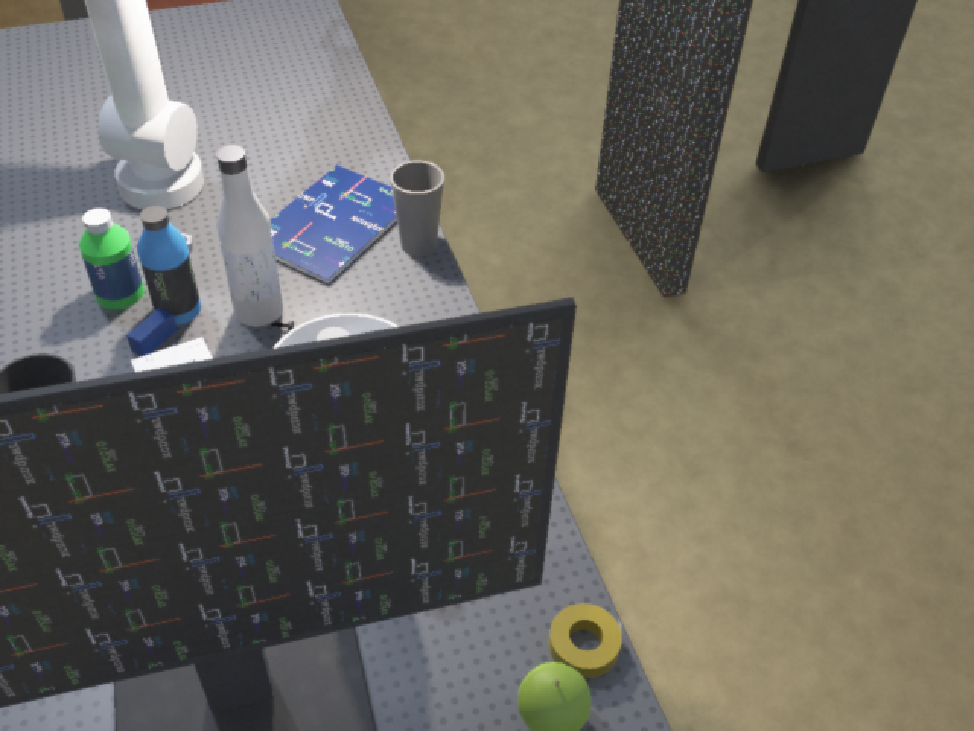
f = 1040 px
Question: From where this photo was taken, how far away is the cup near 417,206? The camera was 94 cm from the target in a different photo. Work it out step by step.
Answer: Real size ≈ 12.1 cm
Edges: (416, 162), (416, 256)
Apparent size = 256 − 162 = 94 px
Depth = focal length × real size / apparent size = 1040 × 12.1 / 94 = 133.9 cm
